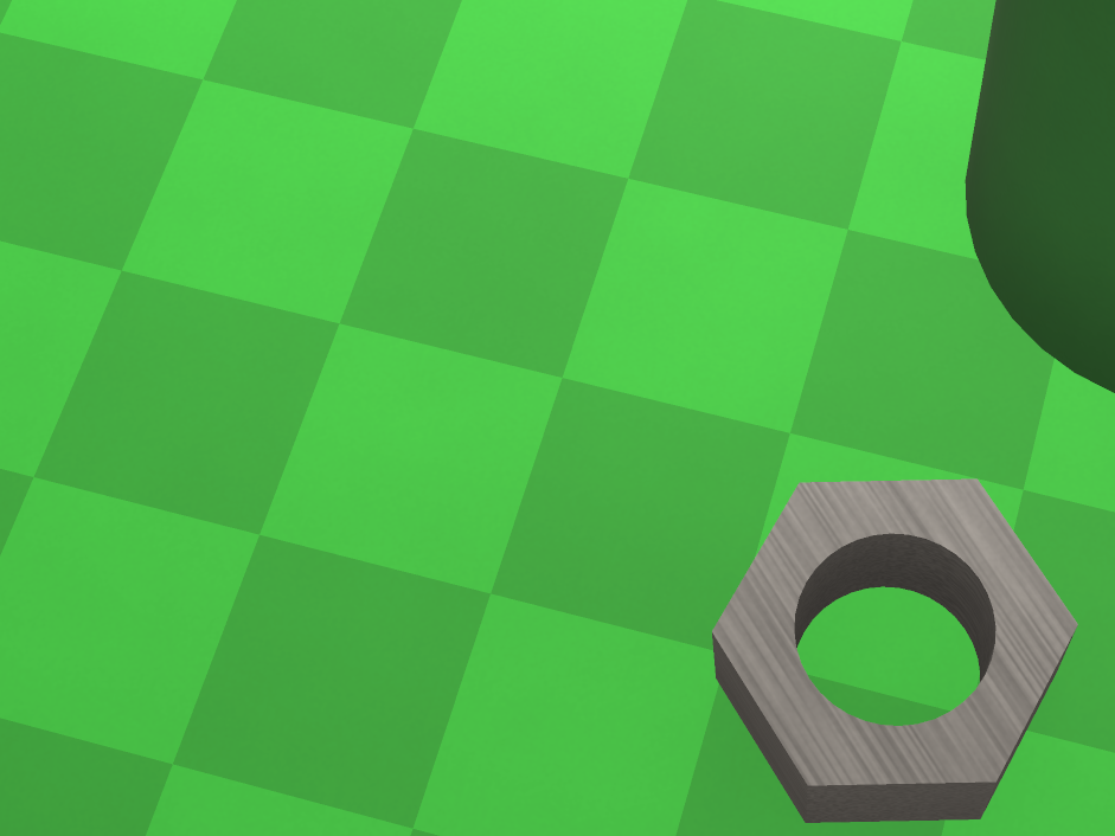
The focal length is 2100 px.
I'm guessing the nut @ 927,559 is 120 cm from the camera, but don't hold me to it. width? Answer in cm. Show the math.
Distance ≈ 25.4 cm
Opposite edges: (714, 654), (1067, 647)
Size in pixels = √((1067 − 714)² + (654 − 647)²) = 353 px
True size = distance × size in pixels / focal length = 25.4 × 353 / 2100 = 4.3 cm
